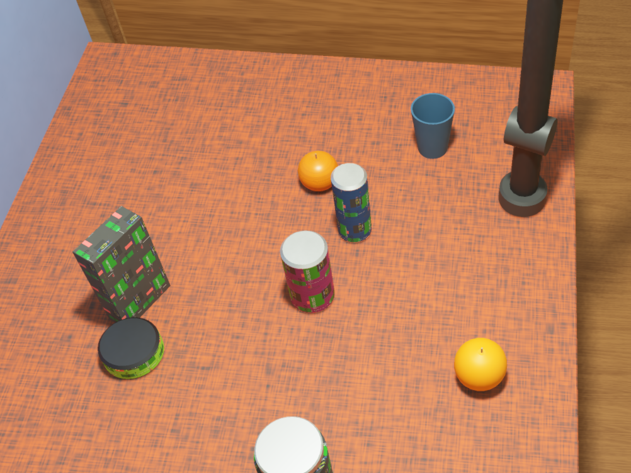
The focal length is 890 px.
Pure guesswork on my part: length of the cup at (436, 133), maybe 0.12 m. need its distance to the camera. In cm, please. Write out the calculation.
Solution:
Real size ≈ 10.8 cm
Edges: (432, 93), (432, 158)
Apparent size = 158 - 93 = 65 px
Depth = focal length * real size / apparent size = 890 * 10.8 / 65 = 147.9 cm
